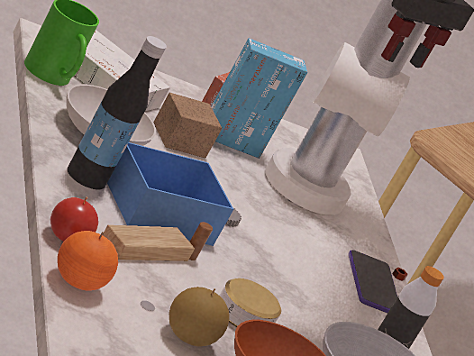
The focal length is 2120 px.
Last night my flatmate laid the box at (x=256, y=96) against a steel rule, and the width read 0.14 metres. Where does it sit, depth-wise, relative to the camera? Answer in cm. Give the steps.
True span ~ 14.0 cm (your figure)
Endpoints: (224, 81), (283, 114)
Span in pixels = sqrt((283 - 224)**2 + (114 - 81)**2) = 68 px
Depth = focal length * true span / span in pixels = 2120 * 14.0 / 68 = 436.5 cm
